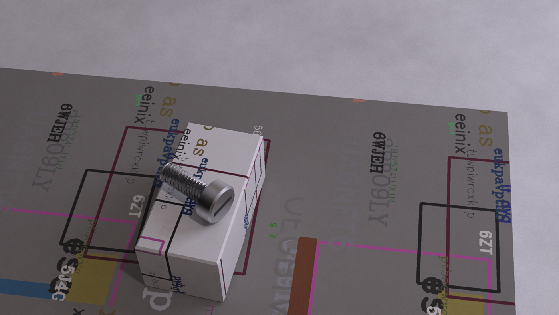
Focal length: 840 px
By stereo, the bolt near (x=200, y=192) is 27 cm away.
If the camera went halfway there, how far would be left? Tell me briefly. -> That would be 13.5 cm.
